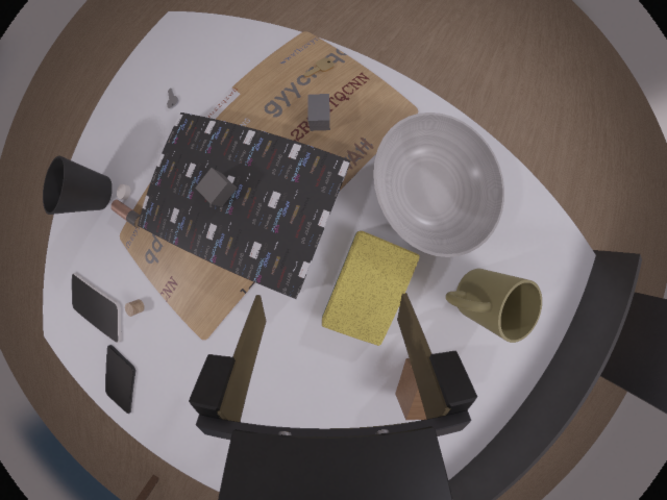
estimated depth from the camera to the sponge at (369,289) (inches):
10
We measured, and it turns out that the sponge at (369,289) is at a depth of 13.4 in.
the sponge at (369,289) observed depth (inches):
13.4
